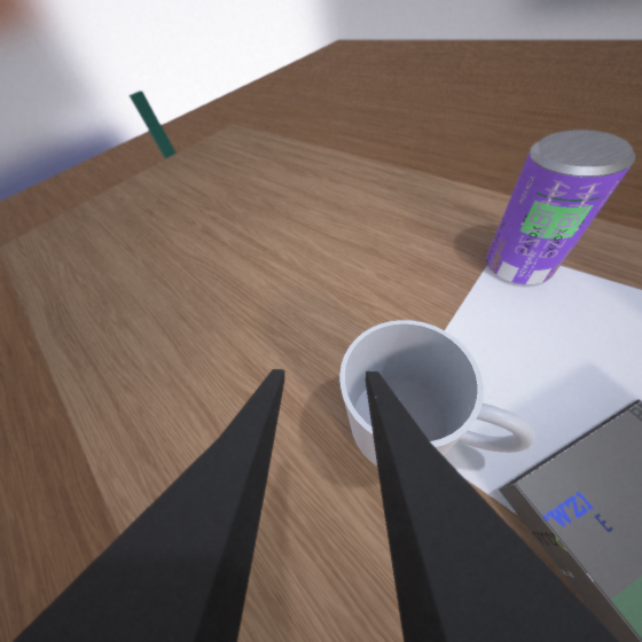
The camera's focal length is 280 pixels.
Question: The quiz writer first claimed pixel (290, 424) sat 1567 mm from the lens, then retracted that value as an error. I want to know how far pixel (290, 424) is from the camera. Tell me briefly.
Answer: I'd estimate 251 mm.

